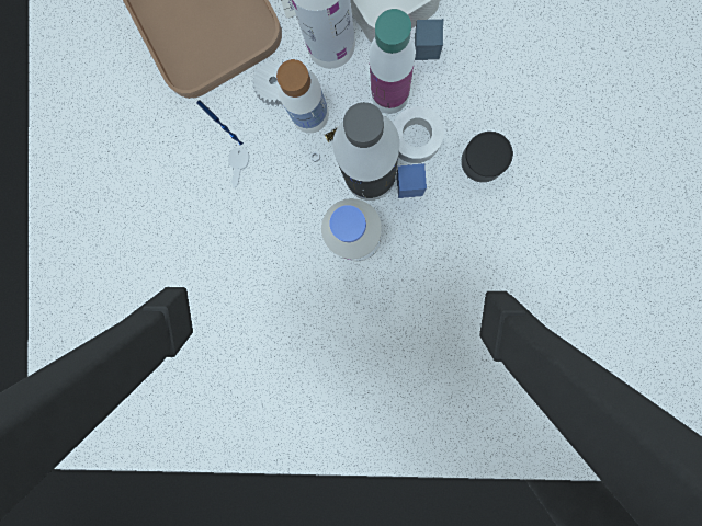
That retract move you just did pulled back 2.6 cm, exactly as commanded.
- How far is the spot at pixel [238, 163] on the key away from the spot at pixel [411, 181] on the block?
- Around 20.4 cm
